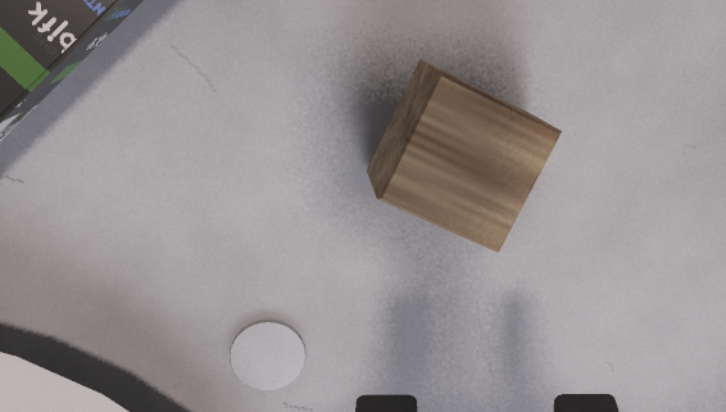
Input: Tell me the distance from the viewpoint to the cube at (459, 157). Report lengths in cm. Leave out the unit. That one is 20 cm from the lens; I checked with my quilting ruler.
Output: 20
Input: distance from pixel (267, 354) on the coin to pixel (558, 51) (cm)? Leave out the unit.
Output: 11.6
